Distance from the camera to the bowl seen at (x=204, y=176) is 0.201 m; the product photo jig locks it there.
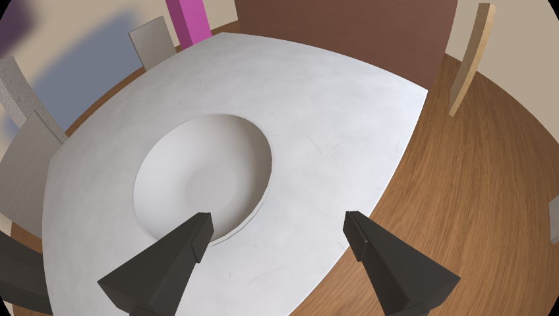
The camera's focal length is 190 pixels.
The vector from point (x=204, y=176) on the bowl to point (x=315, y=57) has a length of 0.316 m.
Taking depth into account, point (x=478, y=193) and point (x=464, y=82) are 0.871 m apart.
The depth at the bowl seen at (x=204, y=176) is 0.201 m.
